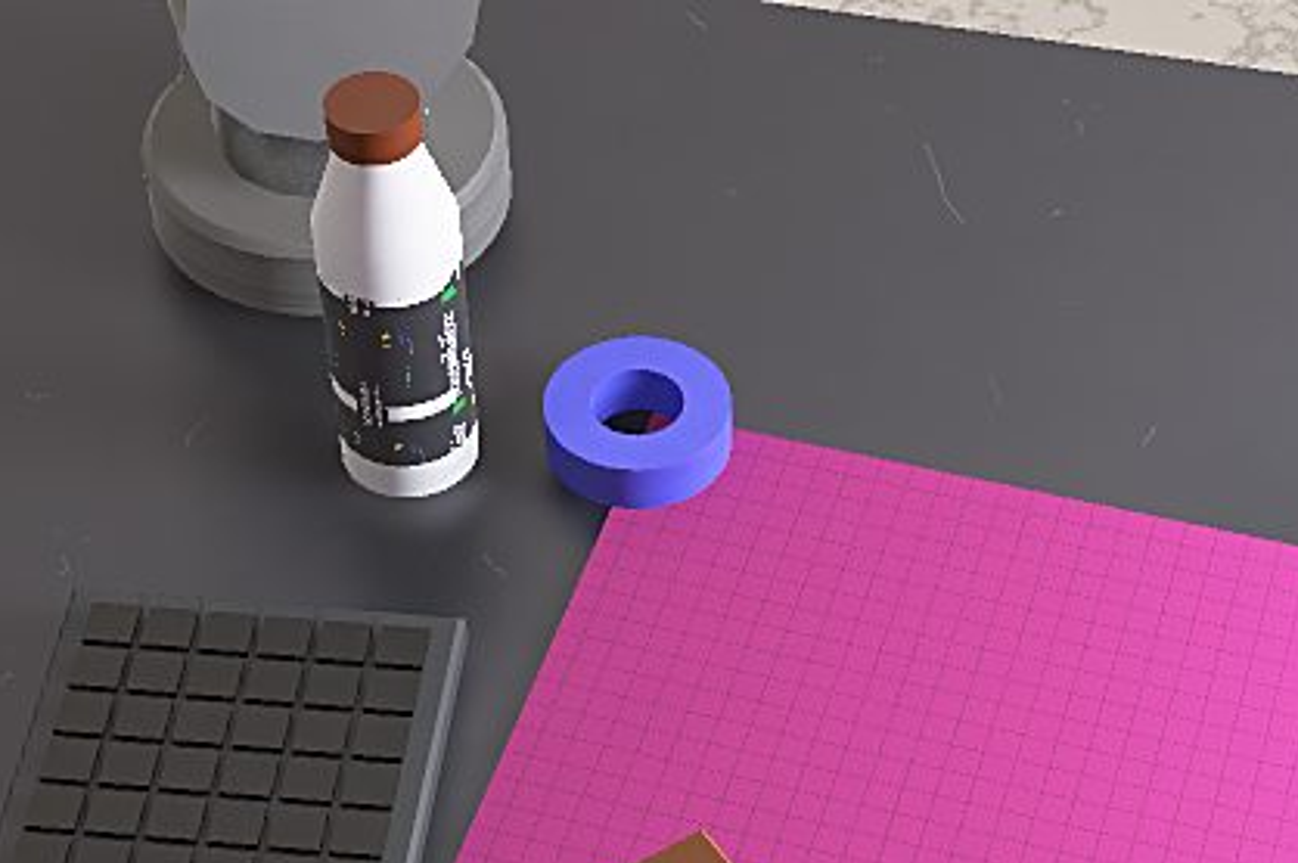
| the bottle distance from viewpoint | 99.2 centimeters |
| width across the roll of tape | 6.3 centimeters |
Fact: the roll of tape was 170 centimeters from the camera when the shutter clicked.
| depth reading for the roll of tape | 170 centimeters |
